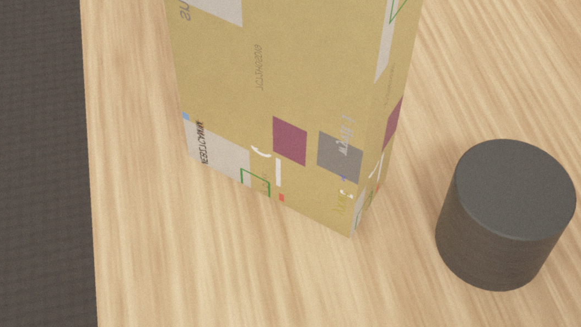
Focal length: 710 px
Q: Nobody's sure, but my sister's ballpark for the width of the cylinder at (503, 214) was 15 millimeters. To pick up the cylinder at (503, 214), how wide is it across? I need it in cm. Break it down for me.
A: Depth ≈ 27.4 cm
Edge pixels: (450, 182), (553, 246)
Size in pixels = √((553 - 450)² + (246 - 182)²) = 121 px
Actual size = depth × size in pixels / focal length = 27.4 × 121 / 710 = 4.7 cm
